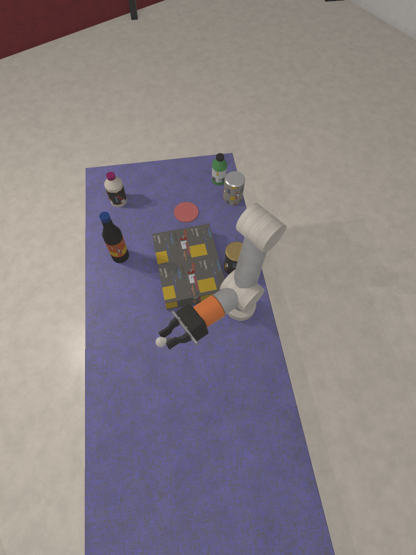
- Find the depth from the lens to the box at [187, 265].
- About 46 inches.
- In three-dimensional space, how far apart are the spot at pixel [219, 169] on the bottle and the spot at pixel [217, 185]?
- I'd say 3.3 inches.
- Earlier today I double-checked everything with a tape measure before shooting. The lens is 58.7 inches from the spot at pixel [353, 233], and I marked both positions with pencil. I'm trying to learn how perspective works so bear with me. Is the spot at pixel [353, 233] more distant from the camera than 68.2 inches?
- no
